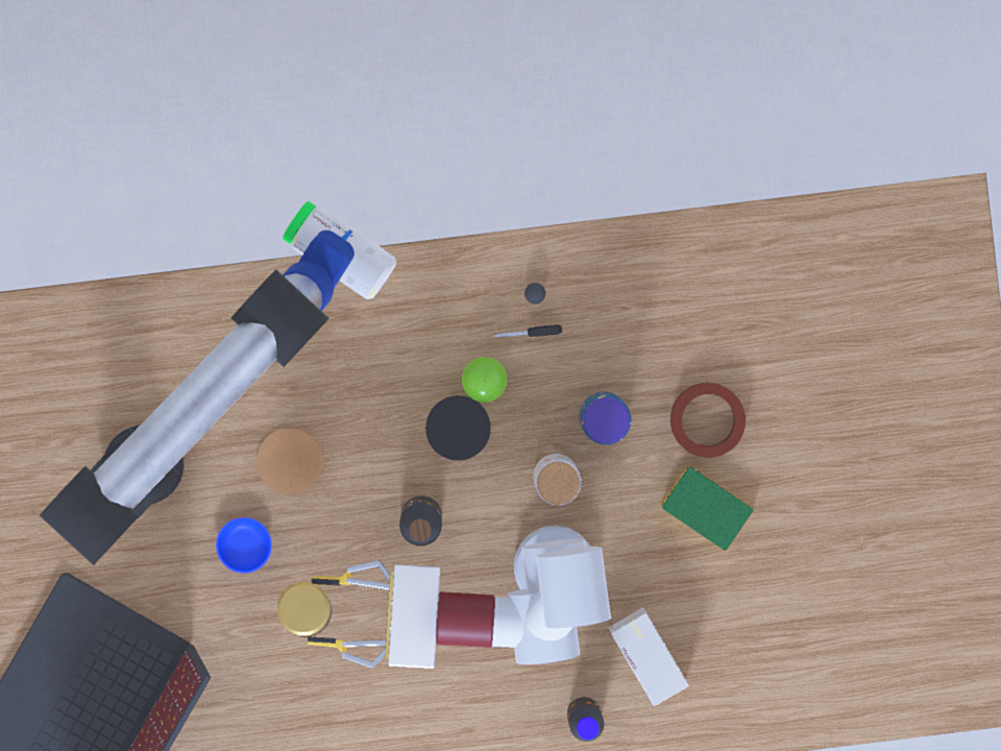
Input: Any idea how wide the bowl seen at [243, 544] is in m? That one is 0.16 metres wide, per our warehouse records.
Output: 0.16 metres.
